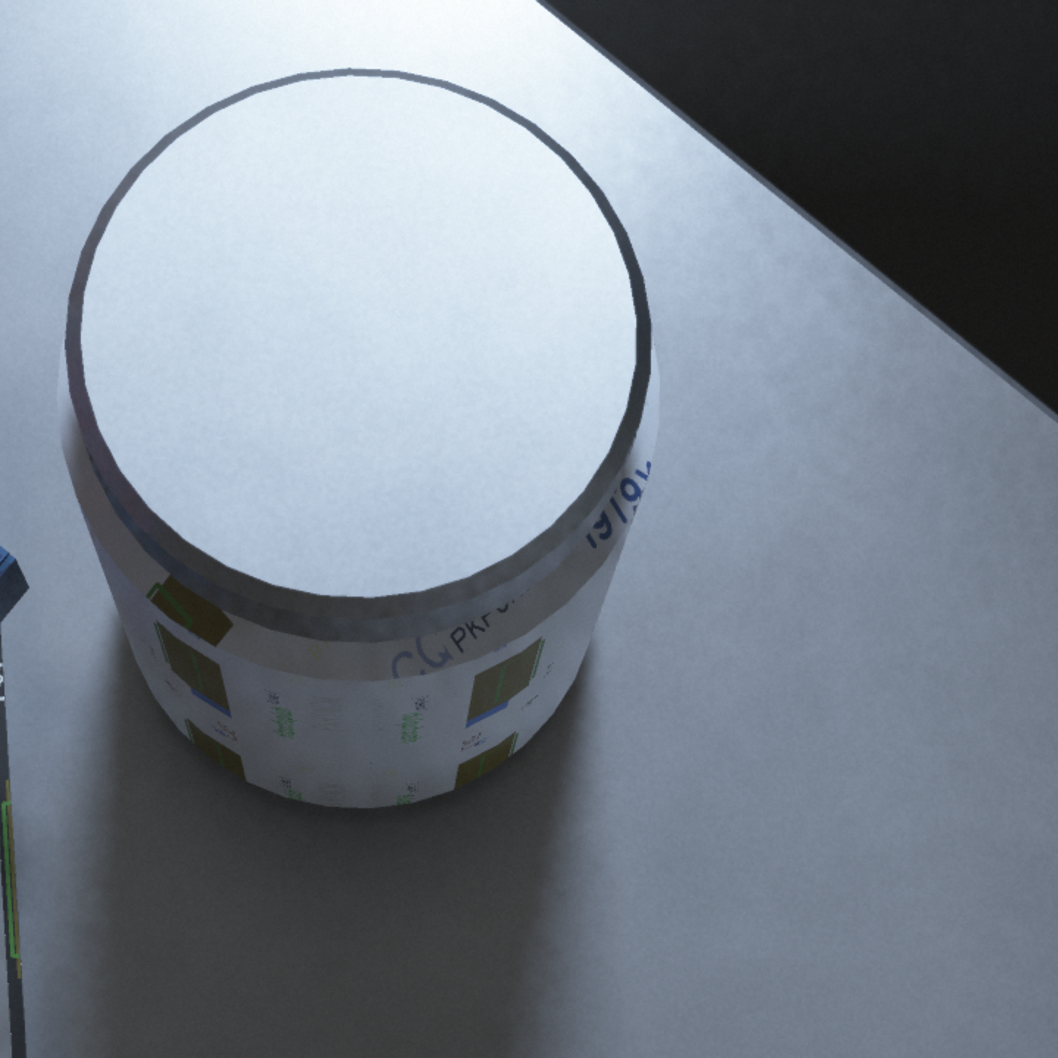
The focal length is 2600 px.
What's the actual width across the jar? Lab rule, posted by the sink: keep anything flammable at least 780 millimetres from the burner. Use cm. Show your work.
Depth ≈ 30.1 cm
Edge pixels: (87, 526), (652, 338)
Apparent size = √((652 - 87)² + (526 - 338)²) = 595 px
Actual size = depth · apparent size / focal length = 30.1 · 595 / 2600 = 6.9 cm
